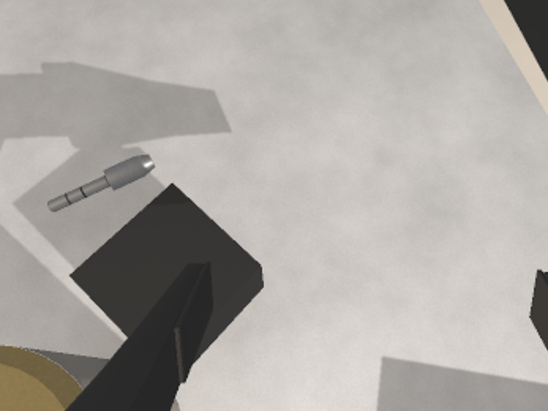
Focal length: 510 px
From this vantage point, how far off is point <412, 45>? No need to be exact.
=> The camera is 31 centimeters from point <412, 45>.
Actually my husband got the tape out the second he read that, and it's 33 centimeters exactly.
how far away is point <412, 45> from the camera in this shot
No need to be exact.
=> 33 centimeters, going by the figure you gave.
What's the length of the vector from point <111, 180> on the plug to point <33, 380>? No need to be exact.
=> 16 centimeters
